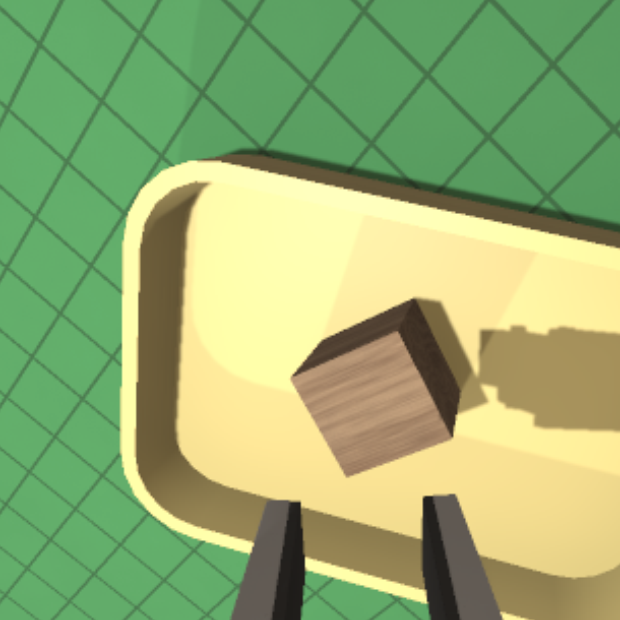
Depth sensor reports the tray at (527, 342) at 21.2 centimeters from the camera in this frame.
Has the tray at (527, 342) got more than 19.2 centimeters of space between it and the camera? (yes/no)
Yes.
